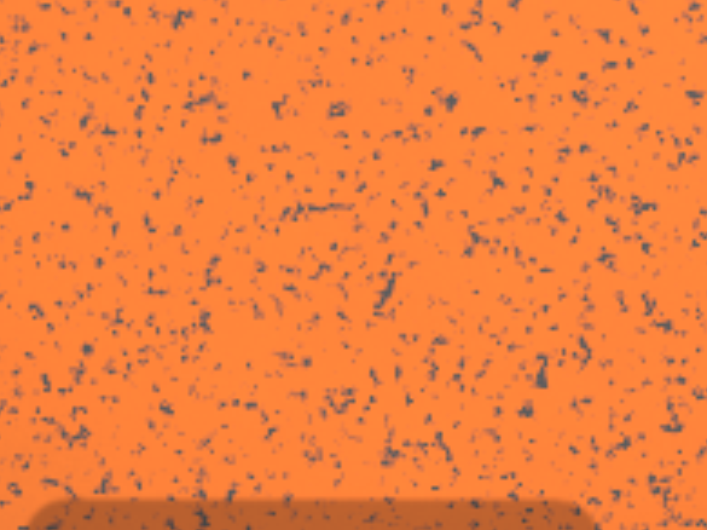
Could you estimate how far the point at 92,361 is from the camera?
13.6 centimeters

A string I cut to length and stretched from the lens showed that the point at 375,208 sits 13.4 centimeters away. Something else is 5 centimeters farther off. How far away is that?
18.4 centimeters

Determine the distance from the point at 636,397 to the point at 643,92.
3.7 centimeters

